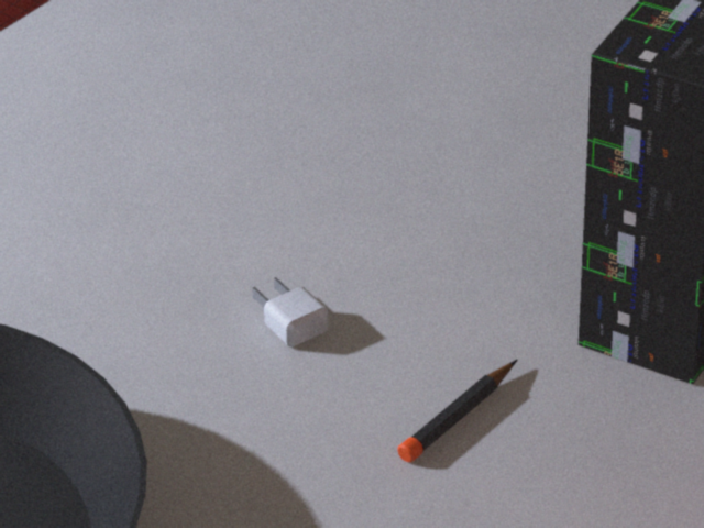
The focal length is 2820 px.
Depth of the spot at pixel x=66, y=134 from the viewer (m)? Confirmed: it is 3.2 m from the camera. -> 3.2 m
